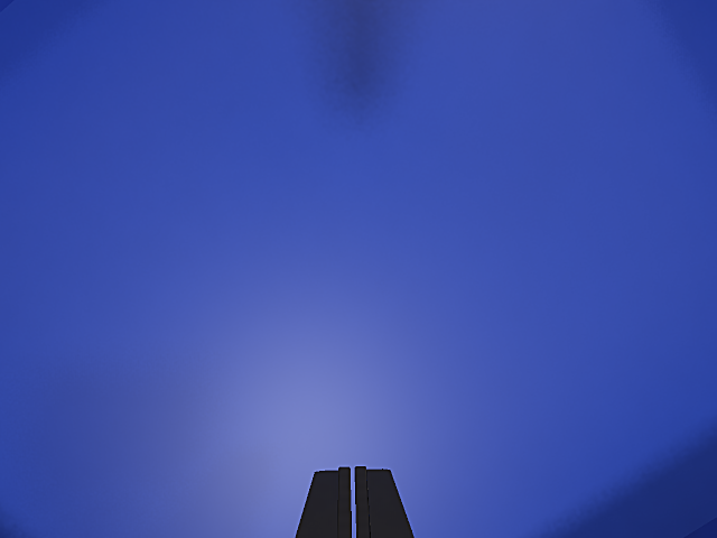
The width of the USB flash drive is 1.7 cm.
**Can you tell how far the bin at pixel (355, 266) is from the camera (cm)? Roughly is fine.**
Looks like 19 cm.

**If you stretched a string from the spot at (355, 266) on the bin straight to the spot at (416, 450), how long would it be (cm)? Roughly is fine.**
approx 6 cm

